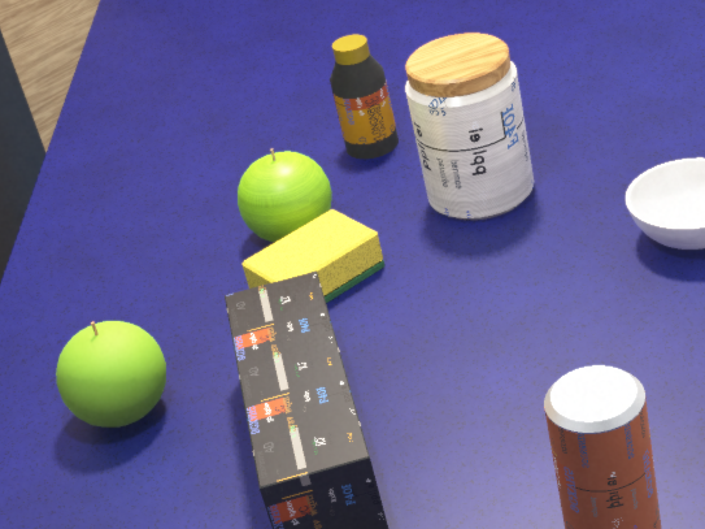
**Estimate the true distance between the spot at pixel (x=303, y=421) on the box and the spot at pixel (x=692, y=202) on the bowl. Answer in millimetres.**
Approx. 389 mm.

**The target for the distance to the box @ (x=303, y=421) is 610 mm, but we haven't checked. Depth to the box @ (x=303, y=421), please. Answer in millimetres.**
Approx. 912 mm.

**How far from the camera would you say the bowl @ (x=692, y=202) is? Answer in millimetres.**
Approx. 1128 mm.

